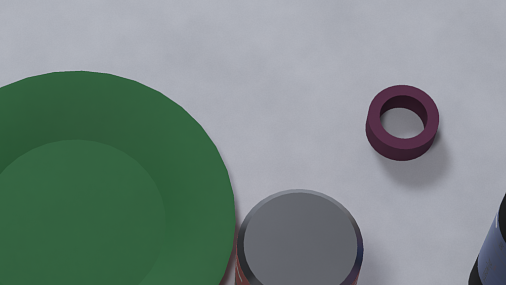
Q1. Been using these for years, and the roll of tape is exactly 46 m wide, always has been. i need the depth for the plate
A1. 1040 mm

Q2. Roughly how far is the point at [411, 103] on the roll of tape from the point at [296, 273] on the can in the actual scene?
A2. 207 mm

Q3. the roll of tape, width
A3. I think there's been a mix-up: it looks like 46 mm, not 46 m.

